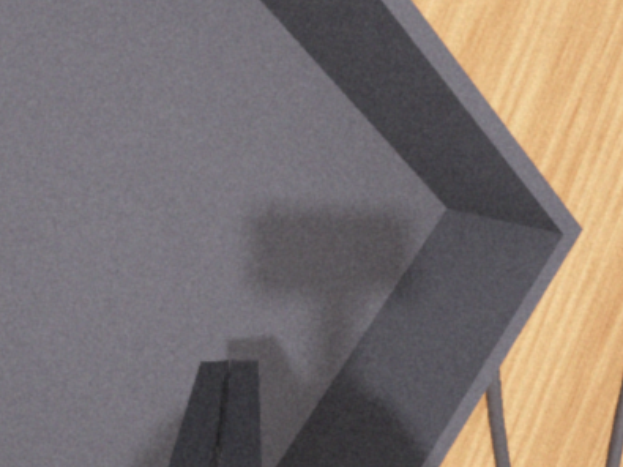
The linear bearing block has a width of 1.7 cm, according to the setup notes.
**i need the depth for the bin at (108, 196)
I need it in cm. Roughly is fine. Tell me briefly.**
The bin at (108, 196) sits about 18 cm away.

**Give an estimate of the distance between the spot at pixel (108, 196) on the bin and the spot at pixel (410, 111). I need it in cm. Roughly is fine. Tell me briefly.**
It comes to 9 cm.

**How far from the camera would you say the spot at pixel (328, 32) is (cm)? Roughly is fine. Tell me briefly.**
I'd estimate 19 cm.

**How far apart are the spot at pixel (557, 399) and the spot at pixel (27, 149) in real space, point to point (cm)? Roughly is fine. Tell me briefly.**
Estimated: 27 cm.

